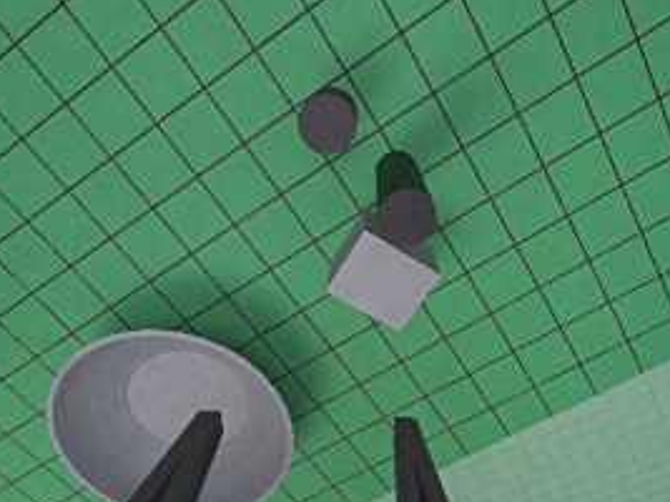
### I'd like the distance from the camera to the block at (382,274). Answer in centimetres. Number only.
24.8

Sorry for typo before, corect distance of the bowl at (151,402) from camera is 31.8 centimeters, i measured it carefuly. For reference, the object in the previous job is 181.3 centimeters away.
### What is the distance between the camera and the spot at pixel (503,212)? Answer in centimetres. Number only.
27.2

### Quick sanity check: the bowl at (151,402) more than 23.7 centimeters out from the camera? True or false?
true

